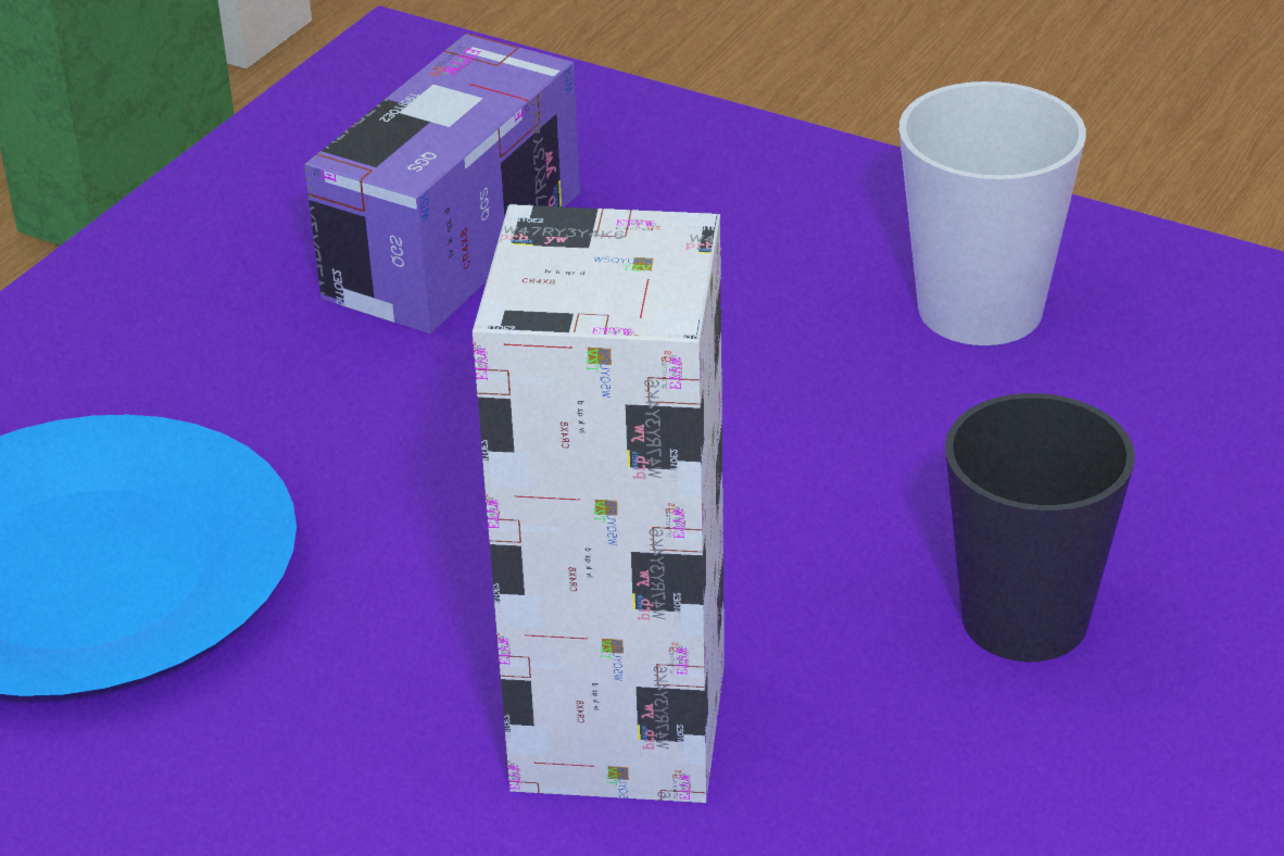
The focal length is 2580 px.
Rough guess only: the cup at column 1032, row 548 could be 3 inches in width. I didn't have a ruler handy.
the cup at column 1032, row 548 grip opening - 2.4 inches
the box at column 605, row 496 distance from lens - 33.1 inches
